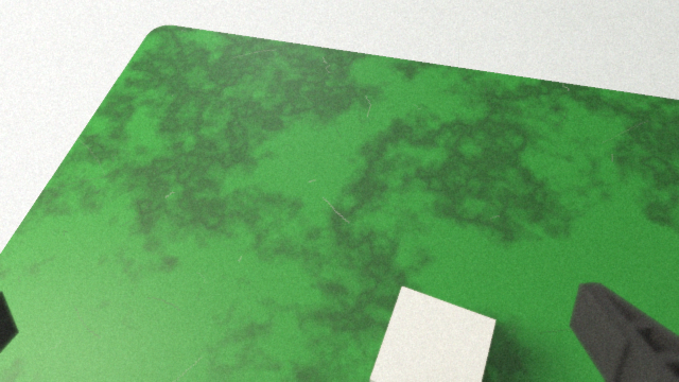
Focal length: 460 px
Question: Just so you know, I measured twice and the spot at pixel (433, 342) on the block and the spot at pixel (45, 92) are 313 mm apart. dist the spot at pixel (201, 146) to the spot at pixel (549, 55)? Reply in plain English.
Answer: A string stretched from the spot at pixel (201, 146) to the spot at pixel (549, 55) would measure 244 mm.

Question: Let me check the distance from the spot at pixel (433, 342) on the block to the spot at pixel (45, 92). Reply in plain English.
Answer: A string stretched from the spot at pixel (433, 342) on the block to the spot at pixel (45, 92) would measure 313 mm.

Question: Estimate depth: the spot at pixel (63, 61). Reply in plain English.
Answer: The distance from the camera to the spot at pixel (63, 61) is 343 mm.

